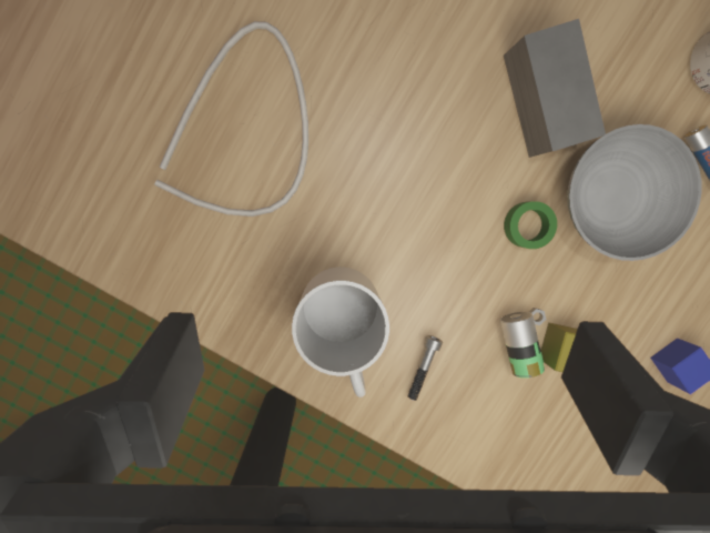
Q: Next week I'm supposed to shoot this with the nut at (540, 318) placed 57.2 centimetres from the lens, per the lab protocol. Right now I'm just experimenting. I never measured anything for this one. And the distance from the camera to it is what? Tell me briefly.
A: Roughly 49.2 centimetres.
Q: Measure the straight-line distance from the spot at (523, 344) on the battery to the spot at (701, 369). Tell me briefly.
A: Straight line: 18.7 centimetres.
